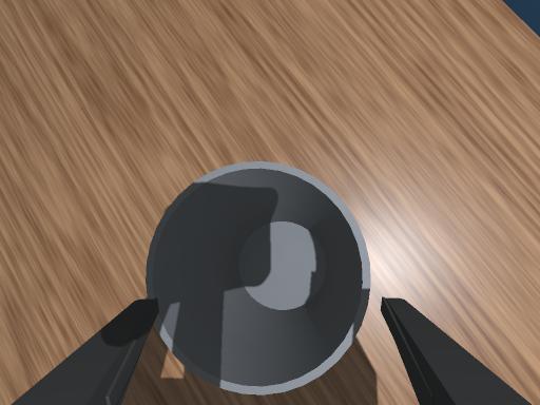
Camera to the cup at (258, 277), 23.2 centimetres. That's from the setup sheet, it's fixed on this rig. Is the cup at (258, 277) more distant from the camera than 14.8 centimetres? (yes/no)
Yes.
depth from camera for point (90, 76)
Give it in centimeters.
About 27.8 centimetres.
